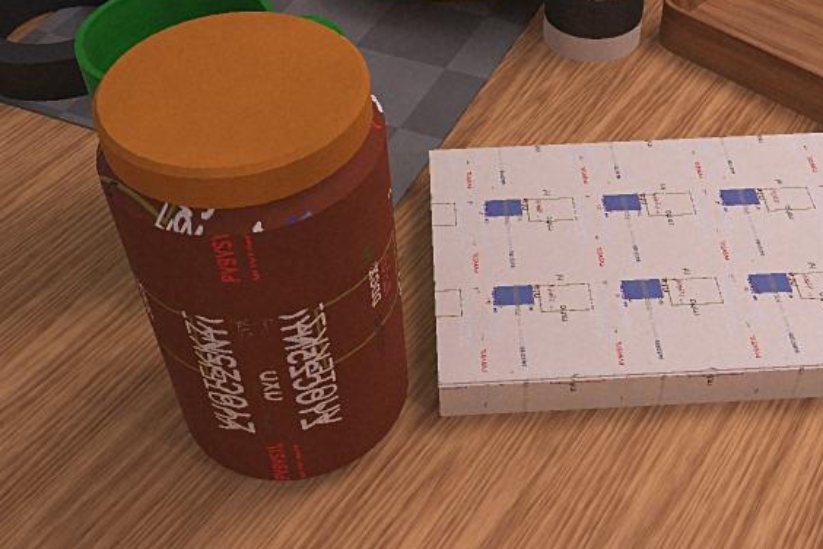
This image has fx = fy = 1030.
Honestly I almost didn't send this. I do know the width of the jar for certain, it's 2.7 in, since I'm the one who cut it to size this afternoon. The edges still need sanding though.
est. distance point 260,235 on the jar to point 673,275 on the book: 6.5 in
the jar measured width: 2.7 in
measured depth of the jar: 9.4 in
